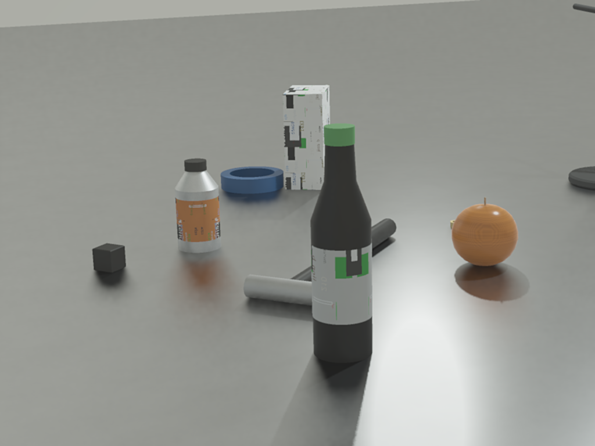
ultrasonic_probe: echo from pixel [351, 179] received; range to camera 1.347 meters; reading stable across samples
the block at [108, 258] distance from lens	1.778 meters
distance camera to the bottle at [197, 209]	1.866 meters
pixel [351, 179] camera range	1.347 meters
